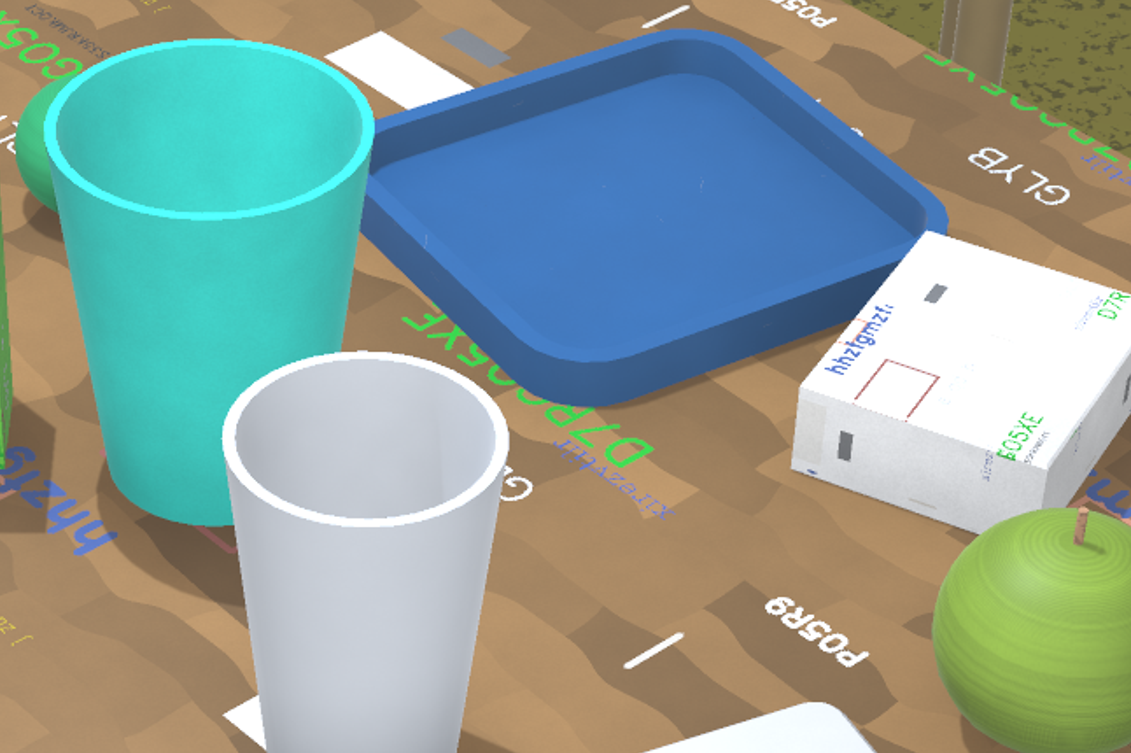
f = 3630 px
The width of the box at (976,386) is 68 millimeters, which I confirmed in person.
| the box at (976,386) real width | 68 millimeters |
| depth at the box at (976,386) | 813 millimeters |
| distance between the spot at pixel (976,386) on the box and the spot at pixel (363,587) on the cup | 190 millimeters |
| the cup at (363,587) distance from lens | 690 millimeters |
